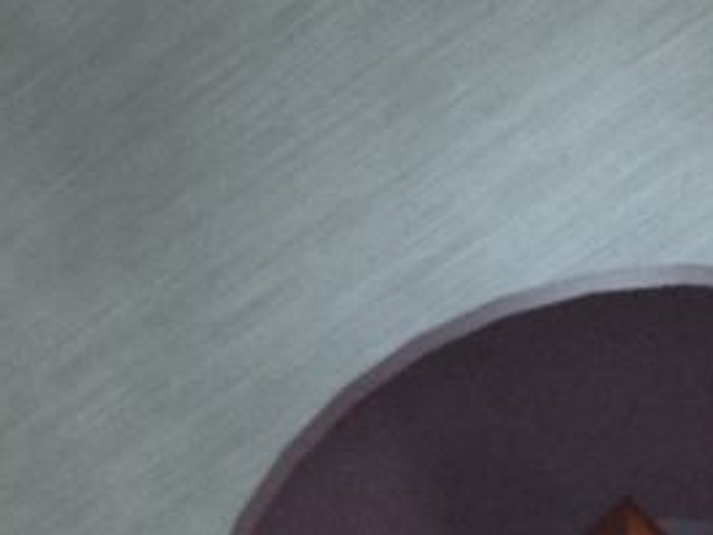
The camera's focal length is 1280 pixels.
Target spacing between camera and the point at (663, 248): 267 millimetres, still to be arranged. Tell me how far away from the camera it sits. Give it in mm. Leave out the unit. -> 232
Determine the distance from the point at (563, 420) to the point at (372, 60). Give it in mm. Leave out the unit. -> 76
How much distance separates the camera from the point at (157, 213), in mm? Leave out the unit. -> 250
